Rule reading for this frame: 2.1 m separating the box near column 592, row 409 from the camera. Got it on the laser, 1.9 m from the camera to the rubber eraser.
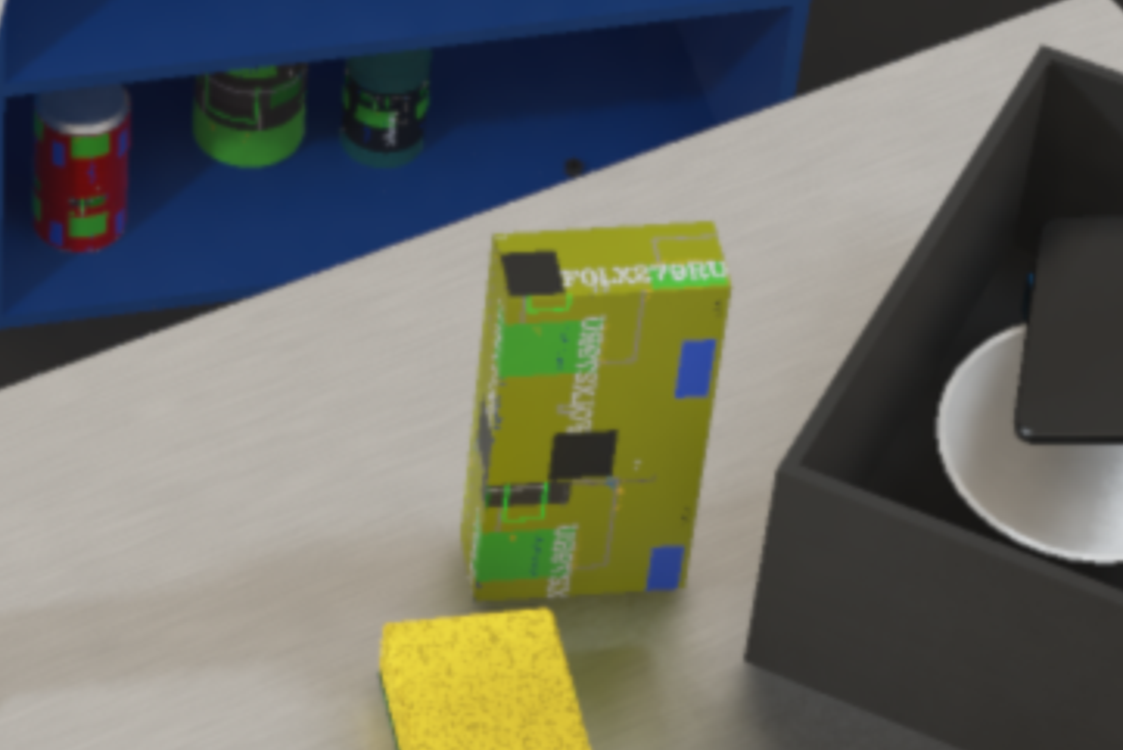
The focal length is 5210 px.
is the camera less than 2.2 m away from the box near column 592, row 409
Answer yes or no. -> Yes.
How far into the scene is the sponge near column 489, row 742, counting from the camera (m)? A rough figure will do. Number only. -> 2.1
